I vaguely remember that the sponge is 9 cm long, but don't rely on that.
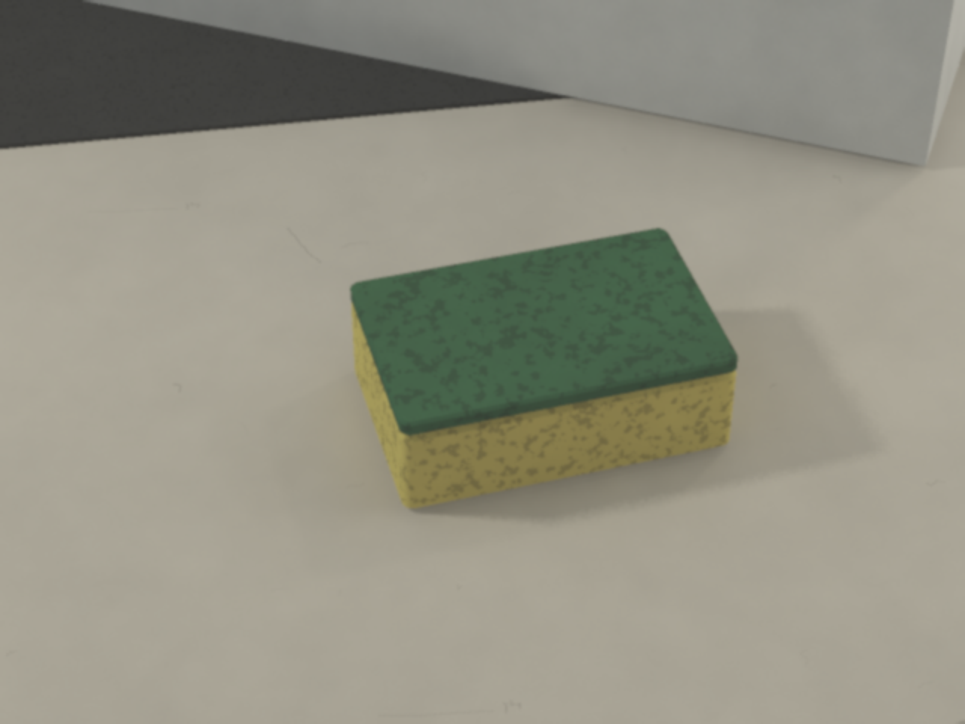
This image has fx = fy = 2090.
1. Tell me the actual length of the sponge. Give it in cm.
12.1 cm
